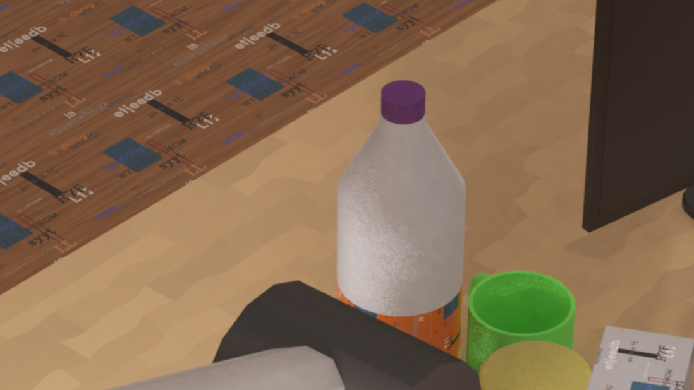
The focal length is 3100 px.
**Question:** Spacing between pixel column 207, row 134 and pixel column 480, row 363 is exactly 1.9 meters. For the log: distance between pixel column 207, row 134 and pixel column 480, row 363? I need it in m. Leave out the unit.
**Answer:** 1.9

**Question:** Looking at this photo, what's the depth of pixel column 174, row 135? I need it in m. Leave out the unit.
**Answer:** 4.5

